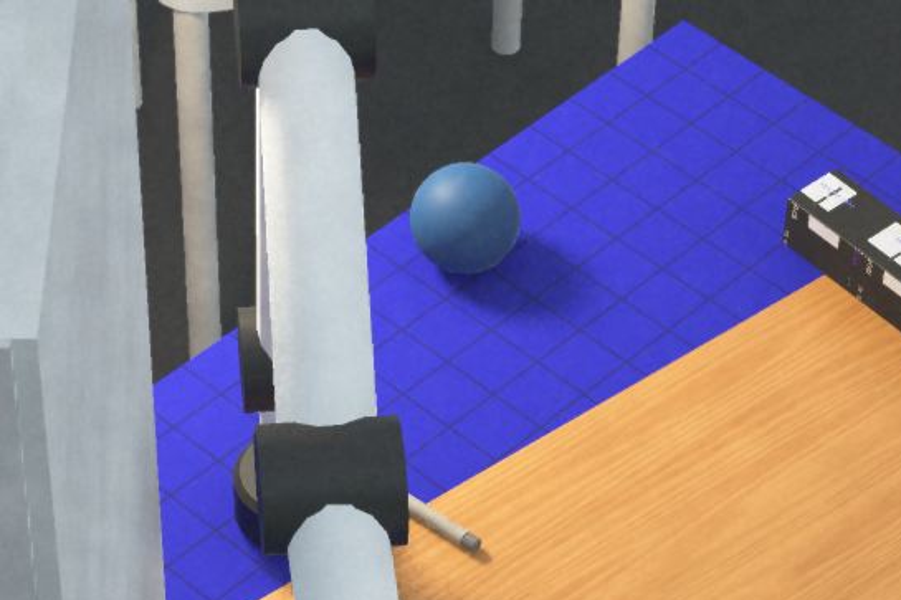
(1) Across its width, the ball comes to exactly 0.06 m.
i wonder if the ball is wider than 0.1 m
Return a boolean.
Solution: False
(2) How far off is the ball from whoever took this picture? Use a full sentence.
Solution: The camera is separated from the ball by 1.83 m.
